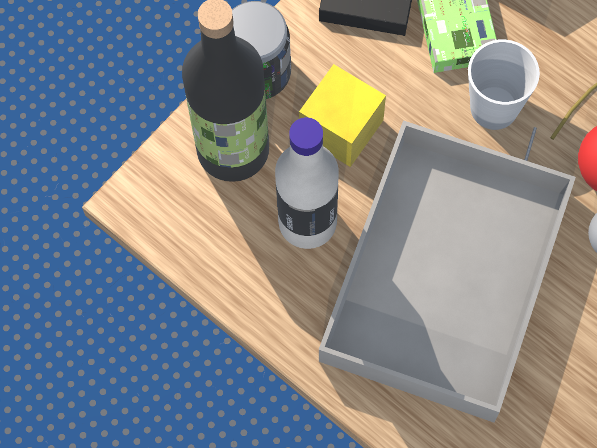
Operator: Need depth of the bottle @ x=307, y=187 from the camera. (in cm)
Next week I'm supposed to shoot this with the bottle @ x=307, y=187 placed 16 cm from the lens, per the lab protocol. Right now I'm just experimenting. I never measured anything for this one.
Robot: 144 cm
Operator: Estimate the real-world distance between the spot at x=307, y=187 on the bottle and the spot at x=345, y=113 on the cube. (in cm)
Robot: 15 cm
